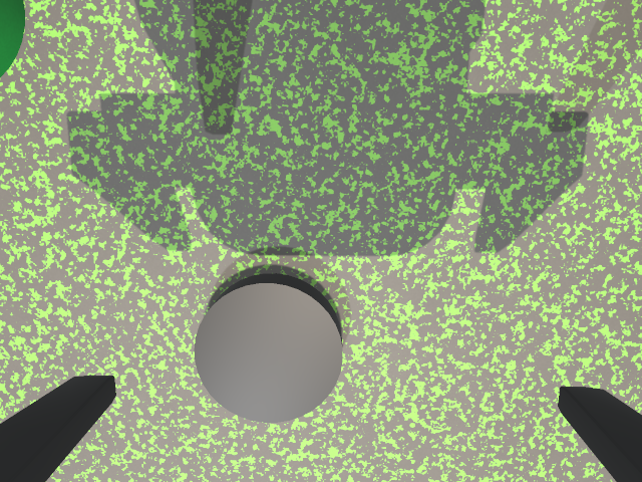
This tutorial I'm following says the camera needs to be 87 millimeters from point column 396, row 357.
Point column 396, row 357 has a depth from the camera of 160 millimeters.
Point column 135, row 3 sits 141 millimeters from the camera.
